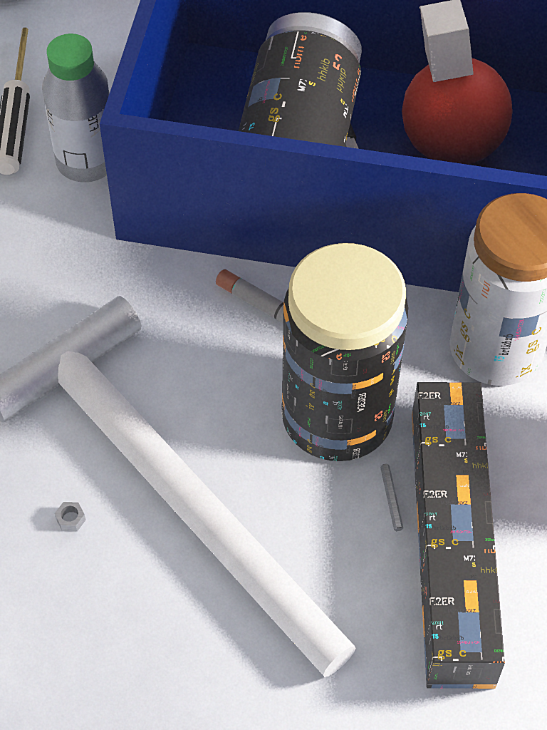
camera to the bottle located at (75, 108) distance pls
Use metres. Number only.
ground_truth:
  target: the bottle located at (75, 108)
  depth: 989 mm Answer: 0.989
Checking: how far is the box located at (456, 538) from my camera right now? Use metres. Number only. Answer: 0.859
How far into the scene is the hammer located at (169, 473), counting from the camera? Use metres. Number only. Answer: 0.901
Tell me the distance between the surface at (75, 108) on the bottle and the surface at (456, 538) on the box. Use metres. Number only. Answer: 0.385
